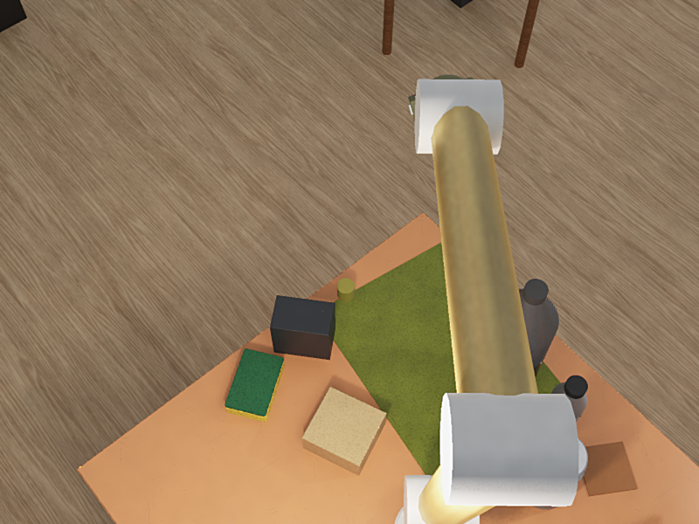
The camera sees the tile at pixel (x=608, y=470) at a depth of 1310 millimeters.
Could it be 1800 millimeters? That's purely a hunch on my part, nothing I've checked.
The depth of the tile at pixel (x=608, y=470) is 1310 millimeters.
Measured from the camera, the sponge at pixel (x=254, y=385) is 1350 millimeters away.
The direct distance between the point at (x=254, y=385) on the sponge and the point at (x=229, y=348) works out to 749 millimeters.
